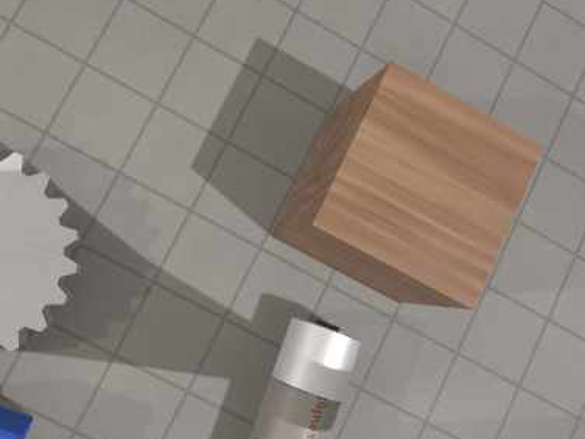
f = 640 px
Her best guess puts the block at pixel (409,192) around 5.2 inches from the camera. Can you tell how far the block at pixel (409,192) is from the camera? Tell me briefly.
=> 5.4 inches from the camera.
